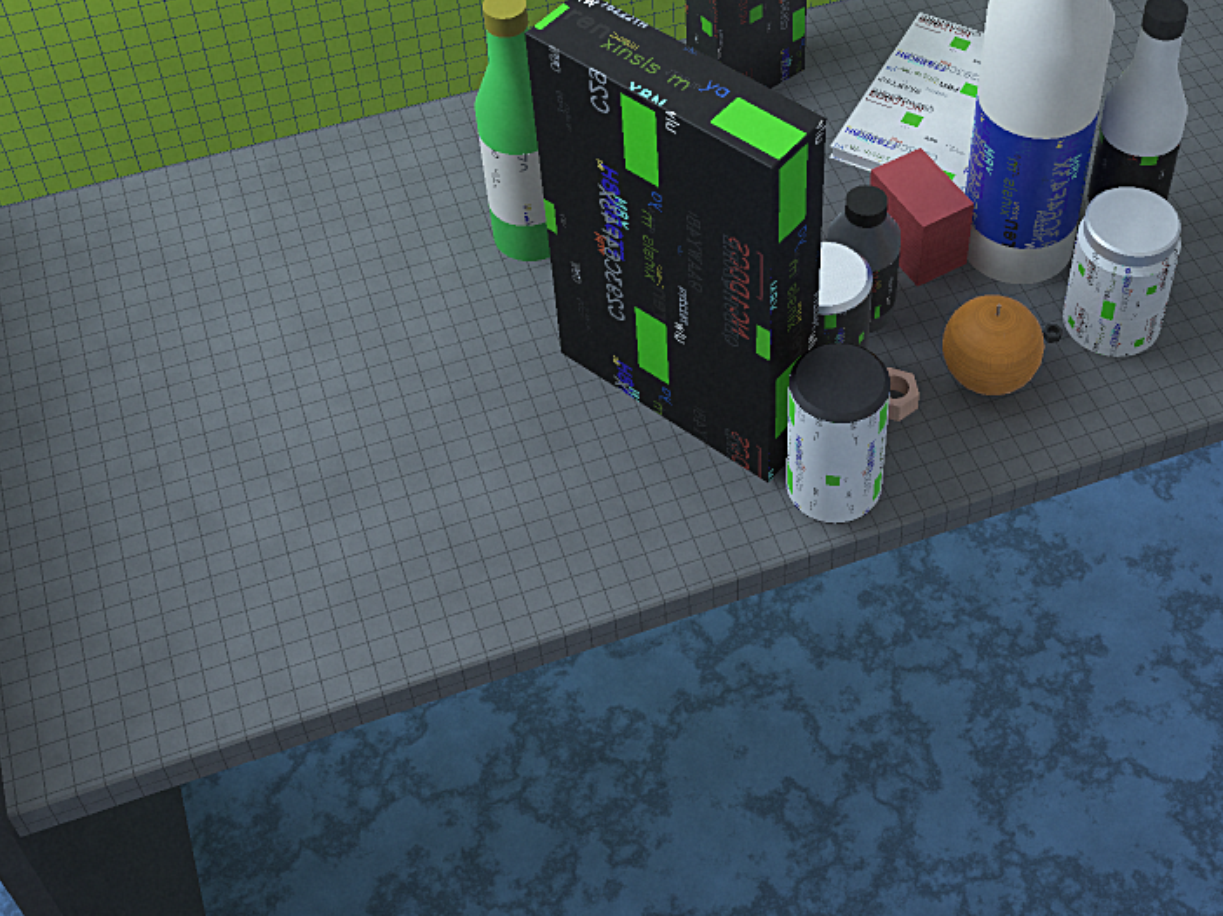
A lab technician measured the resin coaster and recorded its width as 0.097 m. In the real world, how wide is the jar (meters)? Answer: 0.07 m.
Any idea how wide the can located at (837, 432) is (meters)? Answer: 0.06 m.
